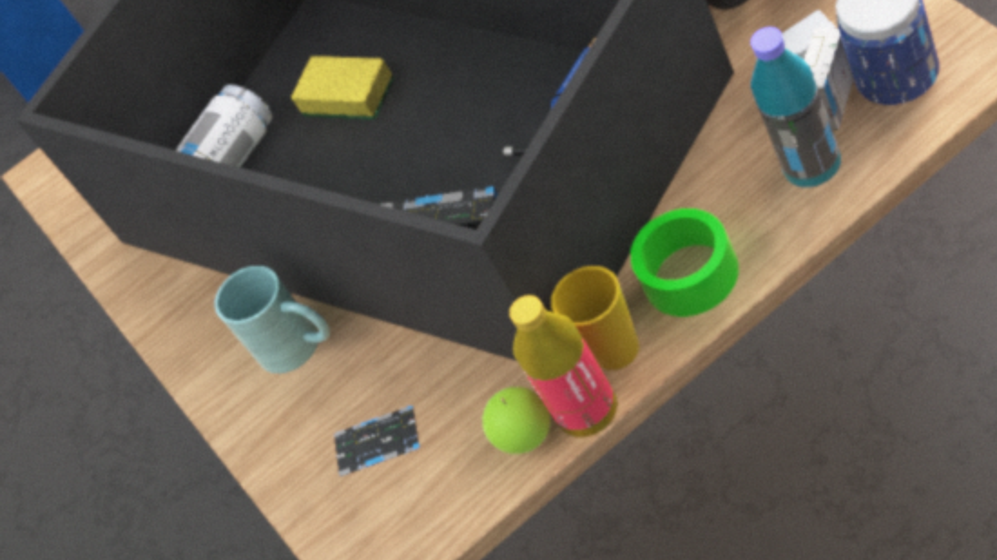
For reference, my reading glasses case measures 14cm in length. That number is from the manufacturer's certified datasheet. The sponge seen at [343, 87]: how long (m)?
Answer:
0.1 m.
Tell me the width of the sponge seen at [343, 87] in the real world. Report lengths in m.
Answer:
0.07 m.
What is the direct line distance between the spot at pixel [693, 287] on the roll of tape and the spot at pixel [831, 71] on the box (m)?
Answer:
0.27 m.
